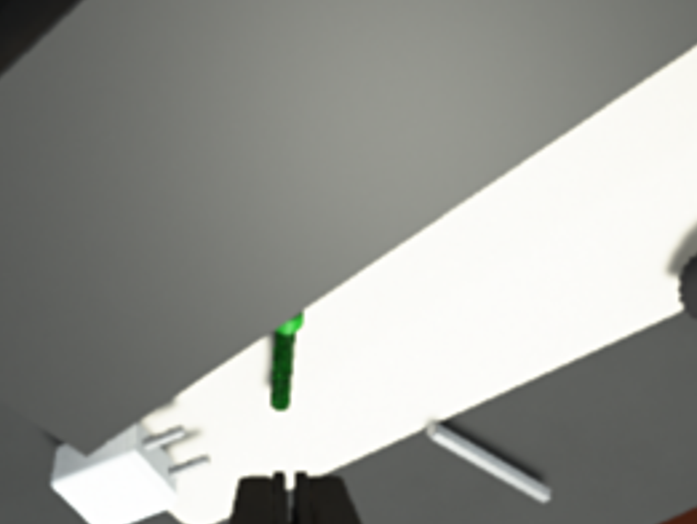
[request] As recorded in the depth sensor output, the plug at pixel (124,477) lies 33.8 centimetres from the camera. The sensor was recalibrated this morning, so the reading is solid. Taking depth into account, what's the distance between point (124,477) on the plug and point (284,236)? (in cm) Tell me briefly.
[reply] I get 16.5 centimetres.
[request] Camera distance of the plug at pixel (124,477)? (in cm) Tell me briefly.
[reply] 33.8 centimetres.
